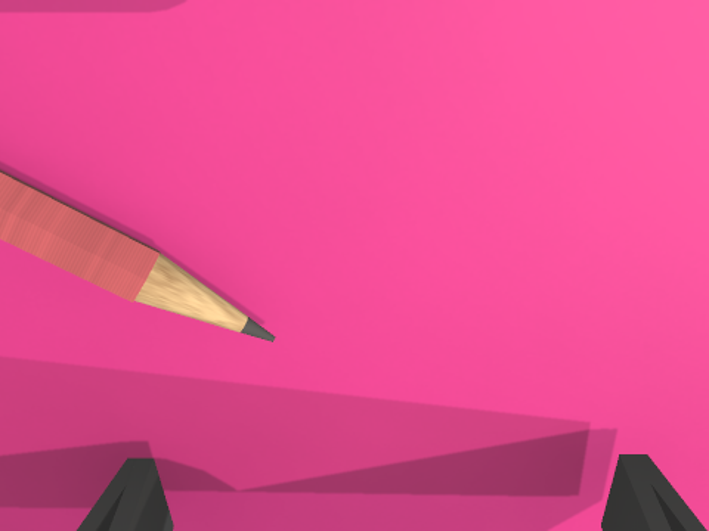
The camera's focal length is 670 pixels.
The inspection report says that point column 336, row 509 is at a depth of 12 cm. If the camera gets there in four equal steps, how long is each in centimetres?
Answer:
3
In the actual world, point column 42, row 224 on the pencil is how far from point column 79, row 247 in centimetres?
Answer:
0.5
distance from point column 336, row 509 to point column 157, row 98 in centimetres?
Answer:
7.8
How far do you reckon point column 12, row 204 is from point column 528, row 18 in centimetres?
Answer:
6.4
